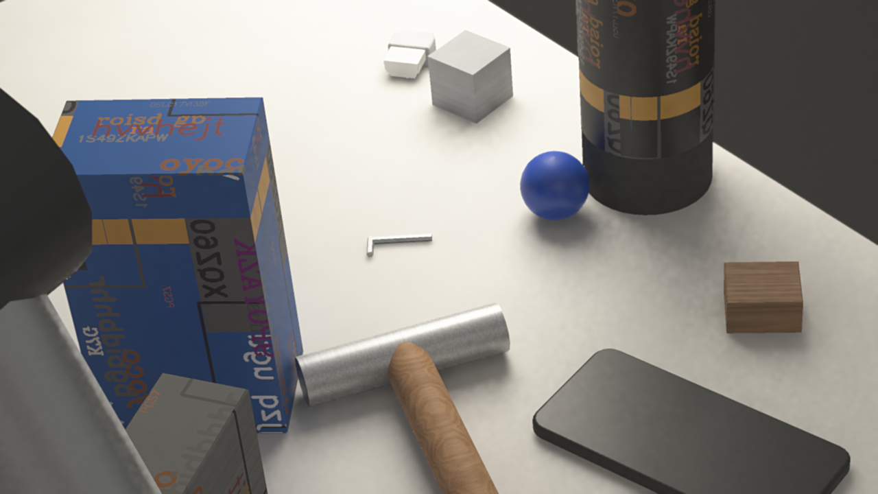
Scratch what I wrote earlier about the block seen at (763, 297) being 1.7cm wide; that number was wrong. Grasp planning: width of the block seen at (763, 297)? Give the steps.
Distance from the camera ≈ 103.9 cm
Endpoints: (724, 297), (802, 296)
Span in pixels = sqrt((802 - 724)^2 + (297 - 296)^2) = 78 px
Focal length ≈ 1980 px
Actual span = distance from the camera * span in pixels / focal length = 103.9 * 78 / 1980 = 4.1 cm
